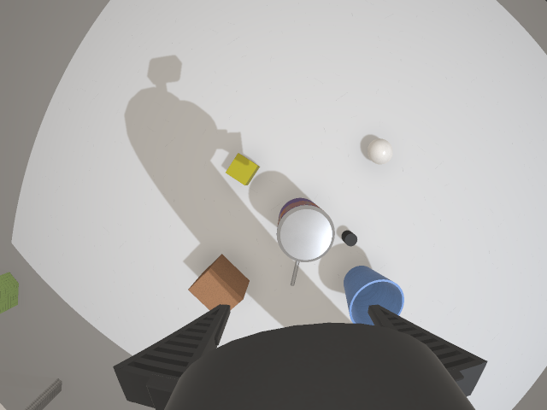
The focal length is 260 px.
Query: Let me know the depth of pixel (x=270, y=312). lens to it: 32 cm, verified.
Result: 32 cm
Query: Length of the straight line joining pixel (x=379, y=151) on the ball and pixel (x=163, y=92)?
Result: 27 cm
